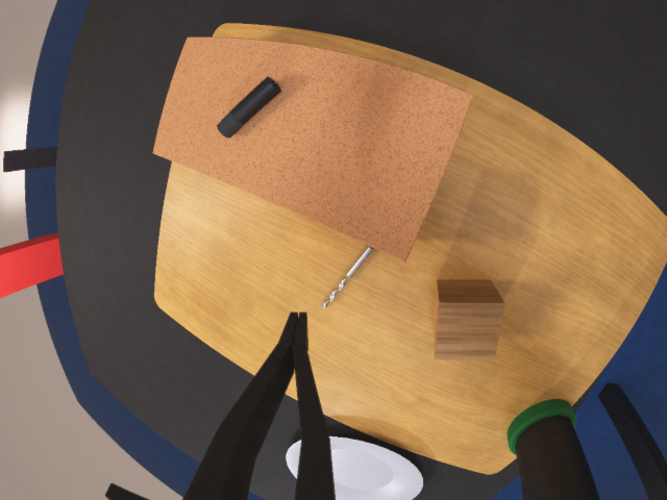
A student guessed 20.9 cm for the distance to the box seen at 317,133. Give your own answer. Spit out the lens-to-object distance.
17 cm
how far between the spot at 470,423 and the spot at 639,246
26.7 cm
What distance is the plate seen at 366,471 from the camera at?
32.3 cm
